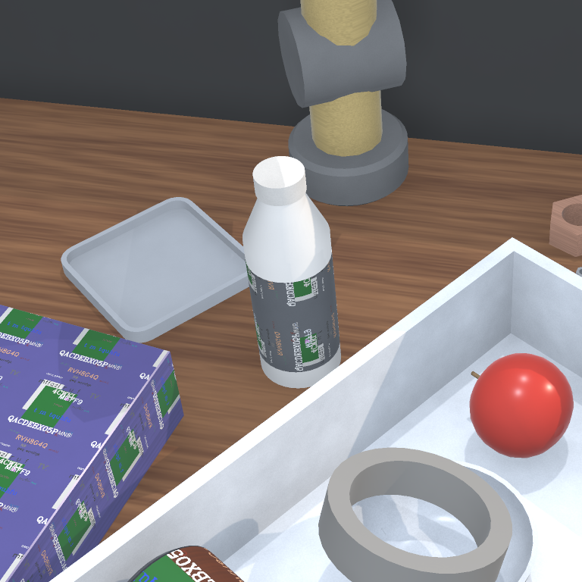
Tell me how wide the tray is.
roughly 110 mm
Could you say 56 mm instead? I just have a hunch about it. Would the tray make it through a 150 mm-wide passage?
yes
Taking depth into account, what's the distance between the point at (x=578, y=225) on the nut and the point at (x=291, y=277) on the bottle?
roughly 261 mm
